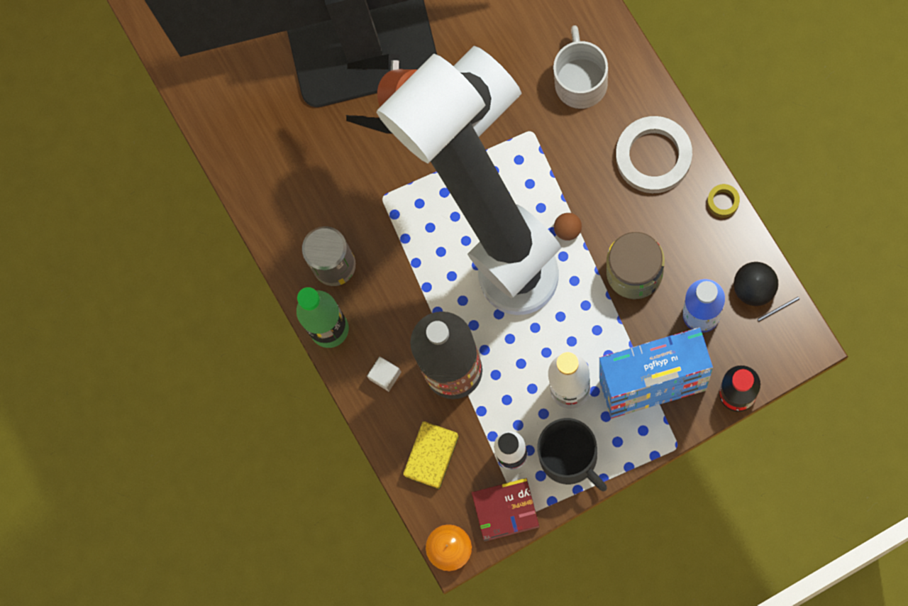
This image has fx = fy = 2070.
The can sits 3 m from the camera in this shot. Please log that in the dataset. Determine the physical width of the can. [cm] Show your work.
Depth = 300.0 cm (your figure)
Edges: (310, 267), (347, 245)
Size in pixels = √((347 − 310)² + (267 − 245)²) = 43 px
True size = depth × size in pixels / focal length = 300.0 × 43 / 2070 = 6.2 cm
